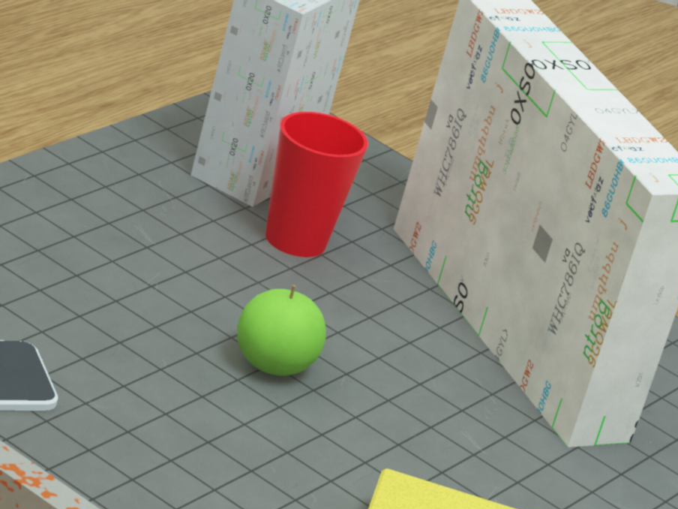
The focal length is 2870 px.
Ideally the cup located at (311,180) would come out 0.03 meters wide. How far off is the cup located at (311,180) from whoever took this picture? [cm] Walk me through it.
Physical size ≈ 5.8 cm
Opposite edges: (273, 170), (345, 198)
Size in the image = √((345 - 273)² + (198 - 170)²) = 77 px
Depth = focal length · physical size / size in the image = 2870 · 5.8 / 77 = 216.2 cm
